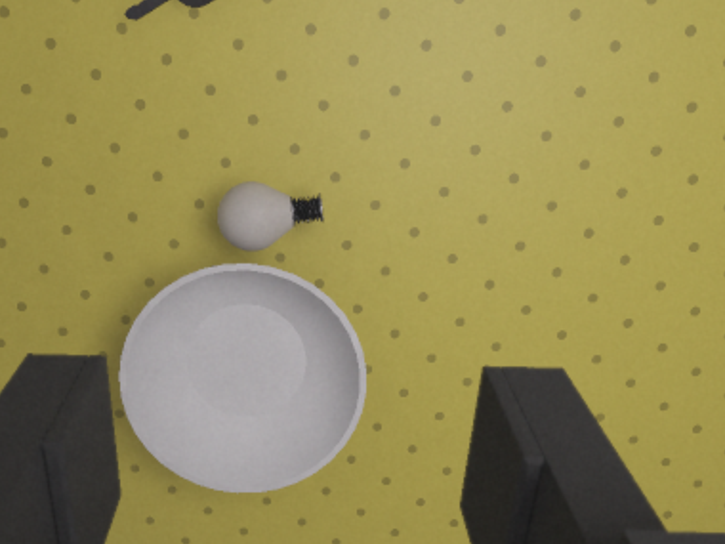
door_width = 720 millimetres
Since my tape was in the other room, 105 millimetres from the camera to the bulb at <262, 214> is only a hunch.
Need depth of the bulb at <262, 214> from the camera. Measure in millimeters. Its depth is about 310 millimetres.
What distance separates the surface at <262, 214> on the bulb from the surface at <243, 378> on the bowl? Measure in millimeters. Roughly 91 millimetres in a straight line.
